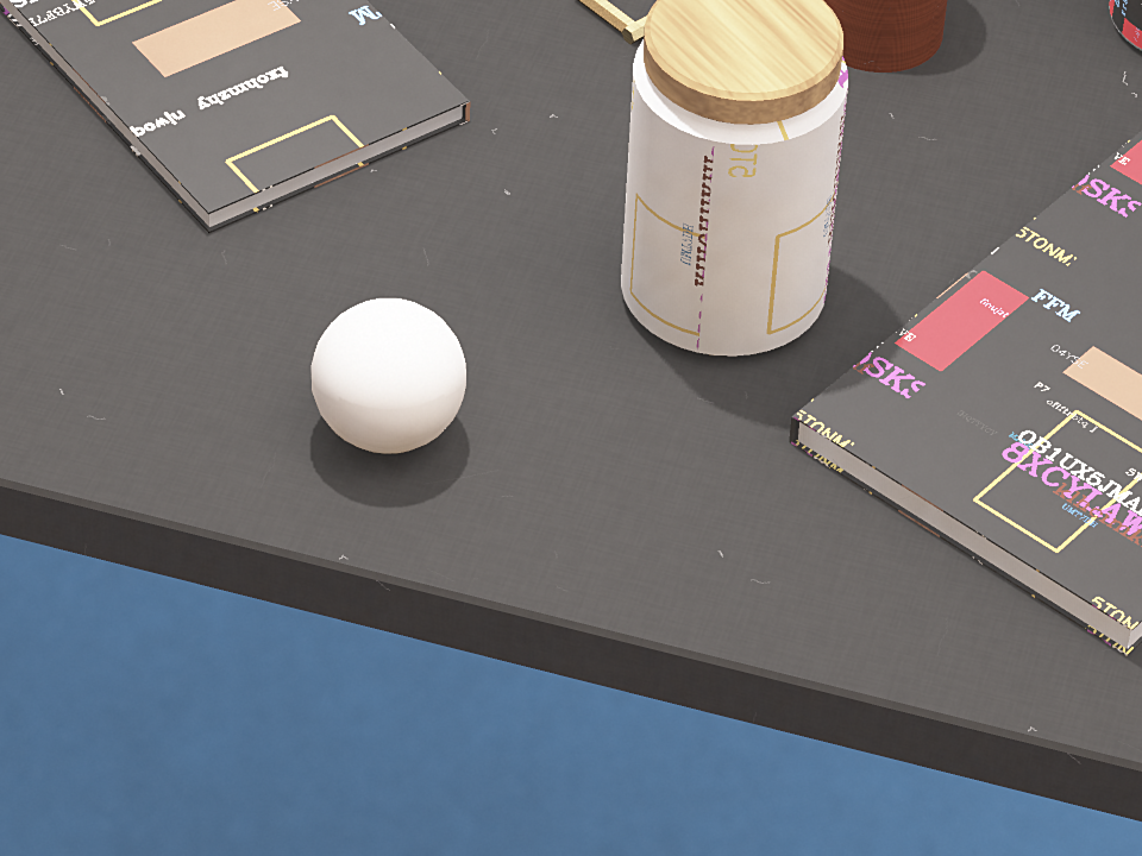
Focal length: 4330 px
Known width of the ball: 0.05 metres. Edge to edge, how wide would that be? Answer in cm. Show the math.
True size ≈ 5.0 cm (your figure)
Answer: 5.0 cm
